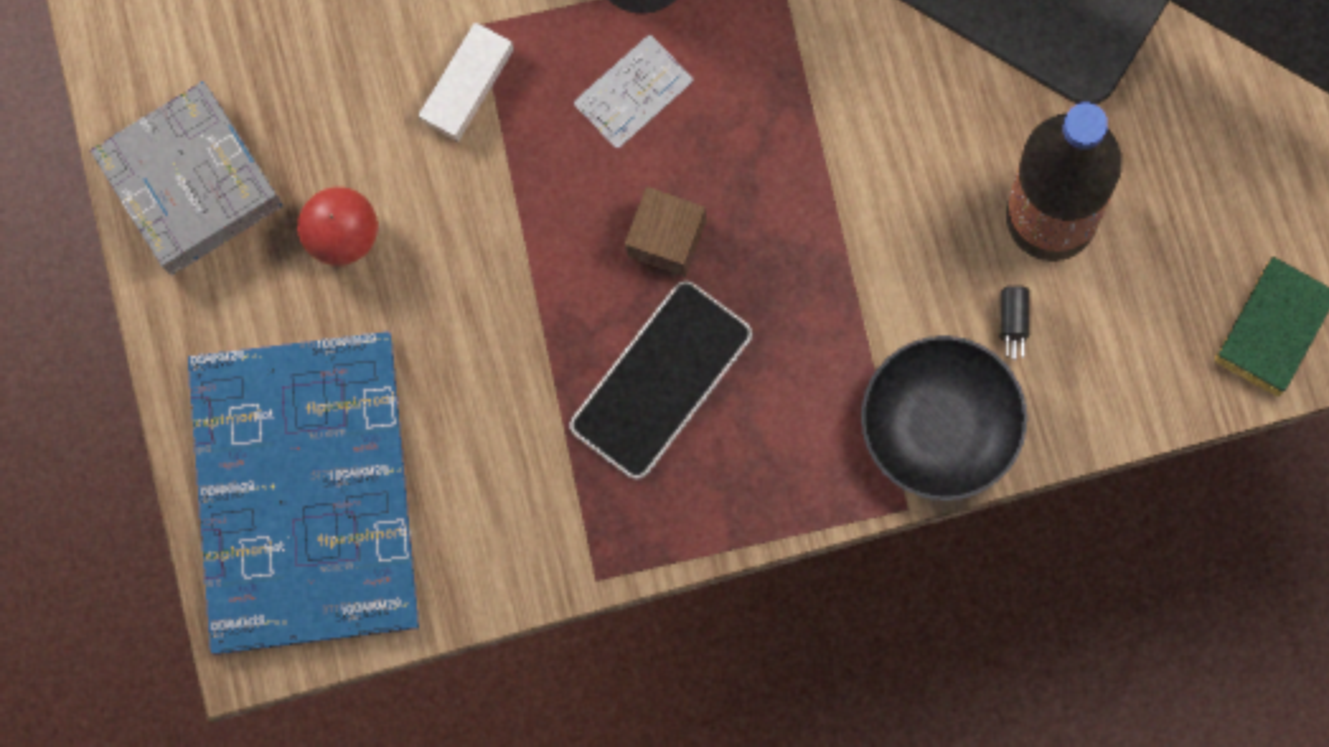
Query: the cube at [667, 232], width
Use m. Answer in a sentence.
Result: The physical width of the cube at [667, 232] comes out to 0.05 metres.
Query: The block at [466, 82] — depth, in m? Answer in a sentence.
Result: The block at [466, 82] has a depth from the camera of 2.46 metres.
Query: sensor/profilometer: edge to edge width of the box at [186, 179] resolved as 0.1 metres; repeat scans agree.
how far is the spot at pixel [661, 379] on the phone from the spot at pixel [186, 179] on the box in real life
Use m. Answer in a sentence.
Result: Measured point to point, the spot at pixel [186, 179] on the box and the spot at pixel [661, 379] on the phone are 0.4 metres apart.
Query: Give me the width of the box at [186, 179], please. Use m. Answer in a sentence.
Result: For the box at [186, 179], the width is 0.1 metres.
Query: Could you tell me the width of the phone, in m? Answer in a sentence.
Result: The width of the phone is 0.07 metres.
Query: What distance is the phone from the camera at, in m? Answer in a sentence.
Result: Along the camera's viewing axis, the phone is 2.31 metres out.
